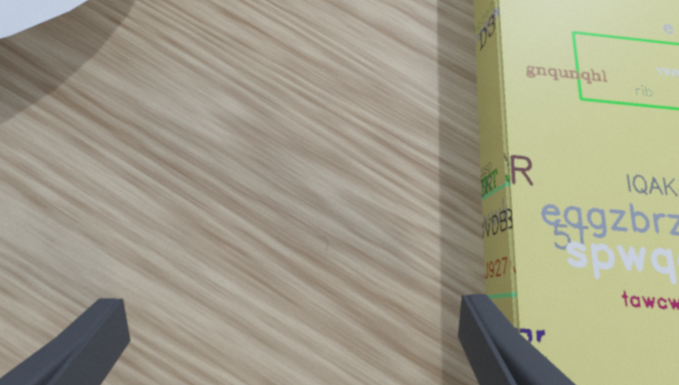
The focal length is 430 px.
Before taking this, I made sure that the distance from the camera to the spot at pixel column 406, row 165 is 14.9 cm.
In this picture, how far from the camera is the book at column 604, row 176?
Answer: 13.5 cm
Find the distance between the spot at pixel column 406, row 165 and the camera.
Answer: 14.9 cm
